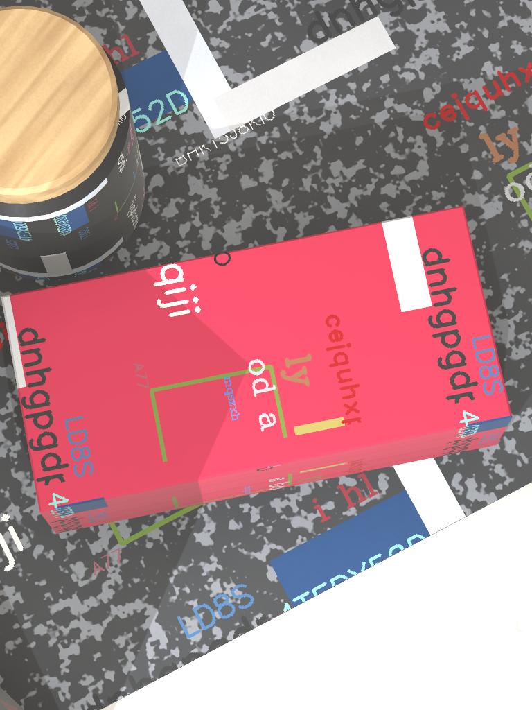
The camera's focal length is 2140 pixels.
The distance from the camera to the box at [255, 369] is 81.8 centimeters.
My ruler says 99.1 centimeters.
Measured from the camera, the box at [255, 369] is 99.1 centimeters away.
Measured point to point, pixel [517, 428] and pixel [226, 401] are 16.1 centimeters apart.
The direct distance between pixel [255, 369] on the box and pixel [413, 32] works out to 22.3 centimeters.
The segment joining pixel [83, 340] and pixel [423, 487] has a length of 18.8 centimeters.
